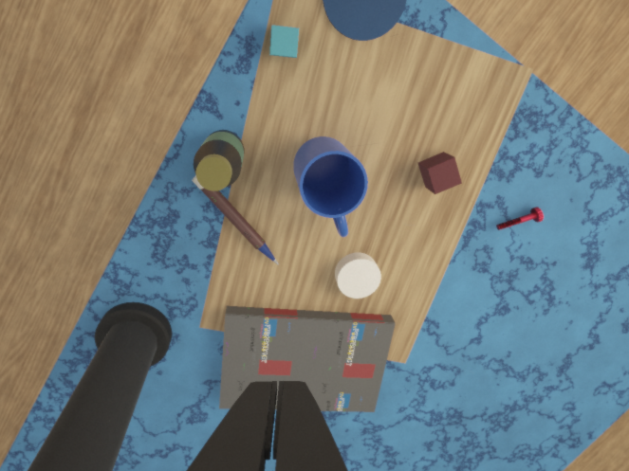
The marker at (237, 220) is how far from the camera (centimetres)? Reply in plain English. The marker at (237, 220) is at a depth of 49.1 centimeters.
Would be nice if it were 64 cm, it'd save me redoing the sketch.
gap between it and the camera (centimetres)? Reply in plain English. The distance from the camera to the marker at (237, 220) is 49.1 centimeters.
